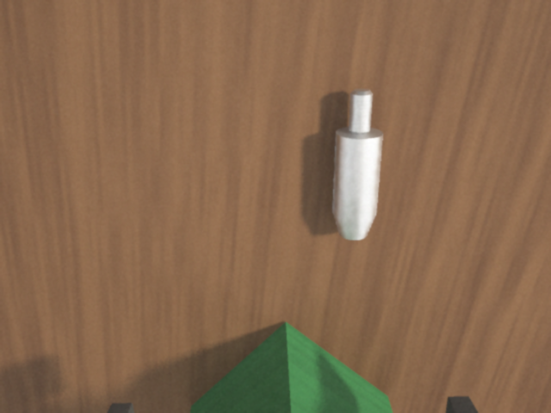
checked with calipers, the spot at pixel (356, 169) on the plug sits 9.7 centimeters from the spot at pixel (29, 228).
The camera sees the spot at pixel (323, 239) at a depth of 14.6 centimeters.
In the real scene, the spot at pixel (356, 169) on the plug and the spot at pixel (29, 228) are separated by 9.7 centimeters, point to point.
